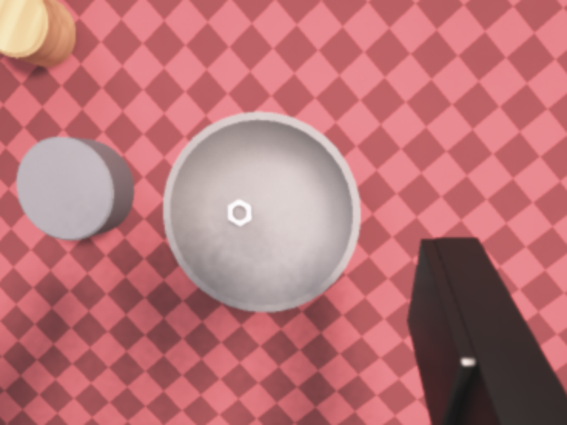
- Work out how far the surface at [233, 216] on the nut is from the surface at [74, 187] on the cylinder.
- 0.07 metres
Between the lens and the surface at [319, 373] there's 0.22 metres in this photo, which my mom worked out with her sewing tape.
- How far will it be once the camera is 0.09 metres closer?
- 0.13 metres
